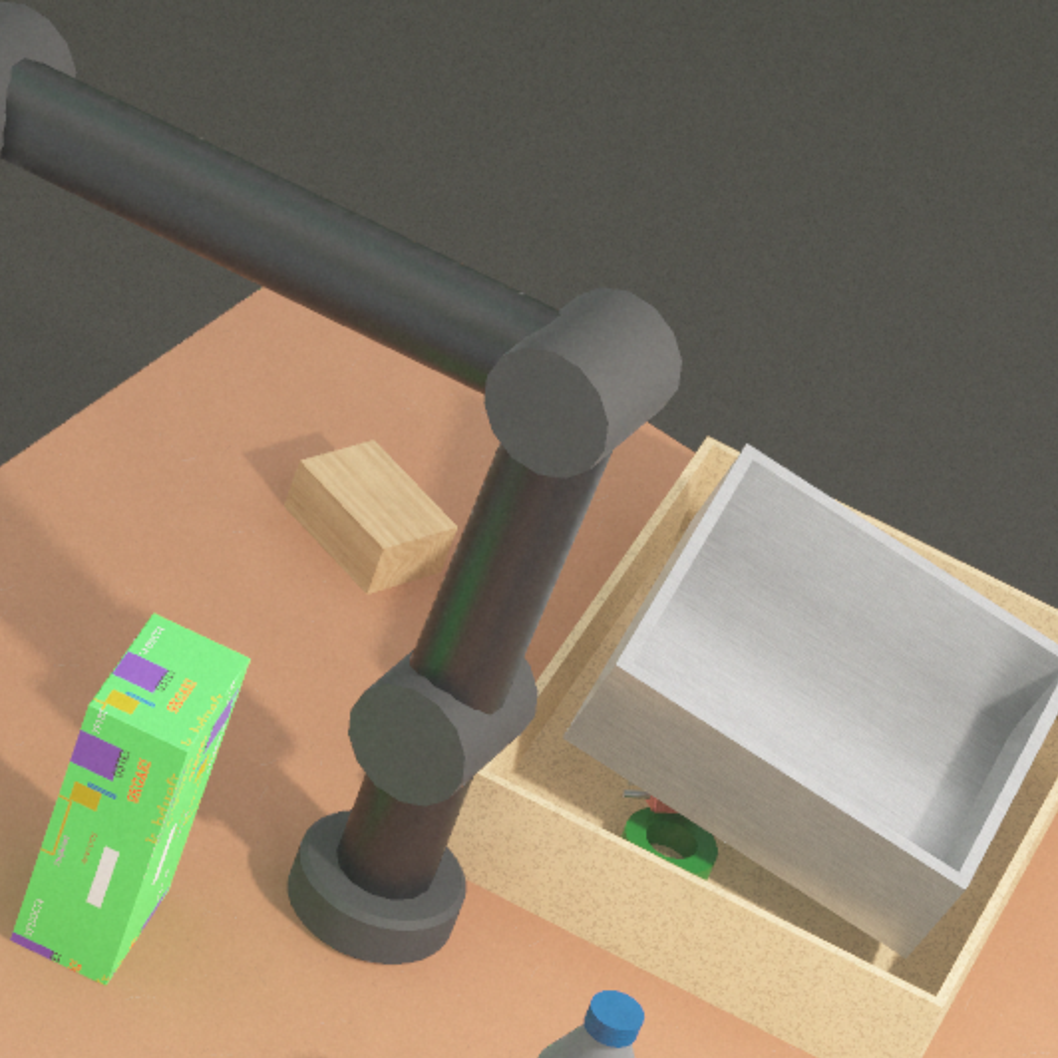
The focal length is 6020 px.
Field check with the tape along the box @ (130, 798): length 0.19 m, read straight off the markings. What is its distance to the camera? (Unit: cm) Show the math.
Physical span = 19.0 cm, as given
Edges: (68, 968), (188, 629)
Apparent span = √((188 − 68)² + (968 − 629)²) = 360 px
Distance = focal length × physical span / apparent span = 6020 × 19.0 / 360 = 317.7 cm
